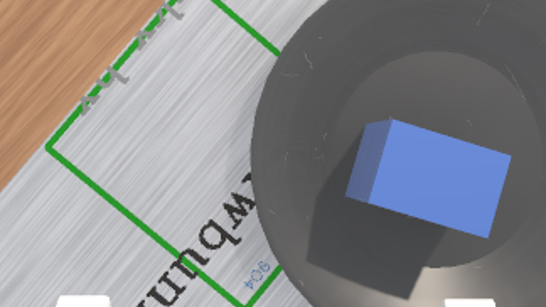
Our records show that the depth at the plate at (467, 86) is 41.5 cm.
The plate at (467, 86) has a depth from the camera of 41.5 cm.
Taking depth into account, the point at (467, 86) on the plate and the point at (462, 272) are 9.2 cm apart.
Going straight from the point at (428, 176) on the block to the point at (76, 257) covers 17.2 cm.
